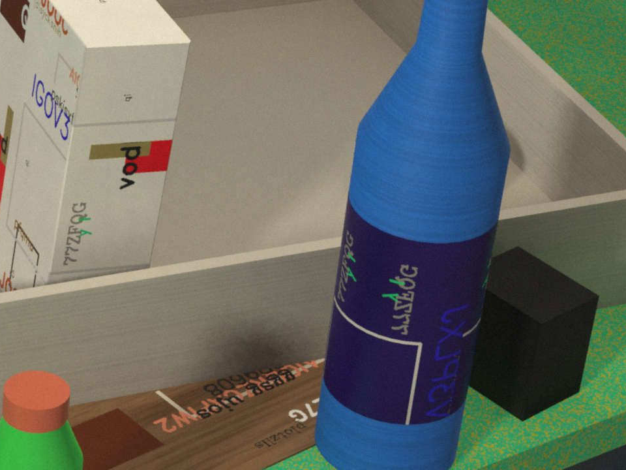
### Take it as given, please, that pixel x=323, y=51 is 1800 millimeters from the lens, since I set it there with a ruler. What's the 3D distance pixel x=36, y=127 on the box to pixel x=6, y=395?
246 millimeters

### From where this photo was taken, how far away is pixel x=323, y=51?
1800 millimeters

